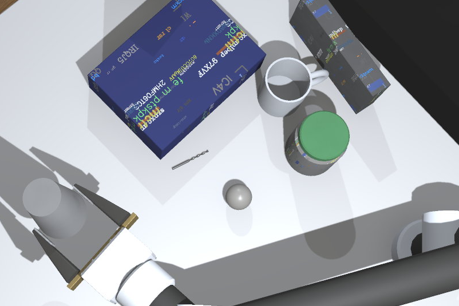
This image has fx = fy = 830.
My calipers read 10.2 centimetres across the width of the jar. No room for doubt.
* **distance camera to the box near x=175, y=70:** 164.7 centimetres
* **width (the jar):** 10.2 centimetres
